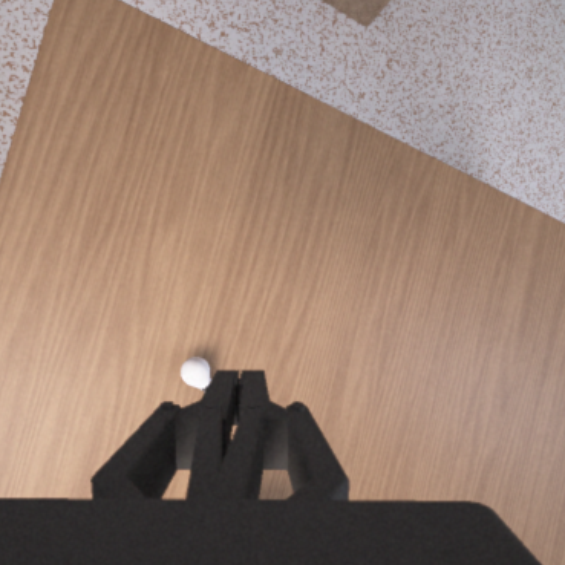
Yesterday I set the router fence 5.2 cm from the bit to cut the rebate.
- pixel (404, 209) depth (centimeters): 39.6
